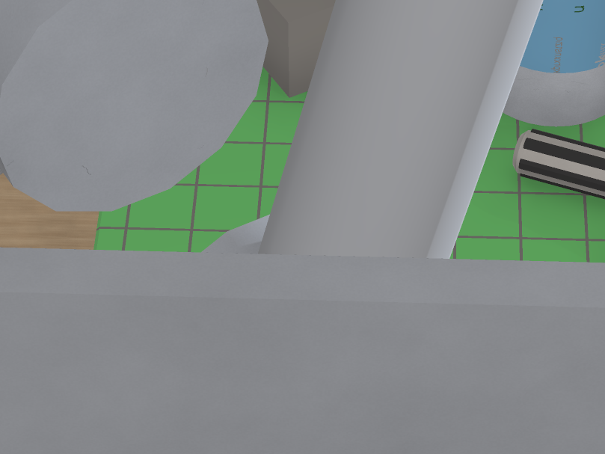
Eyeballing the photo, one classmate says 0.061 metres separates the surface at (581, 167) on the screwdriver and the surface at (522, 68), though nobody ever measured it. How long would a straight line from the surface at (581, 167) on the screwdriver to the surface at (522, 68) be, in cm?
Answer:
~7.1 cm
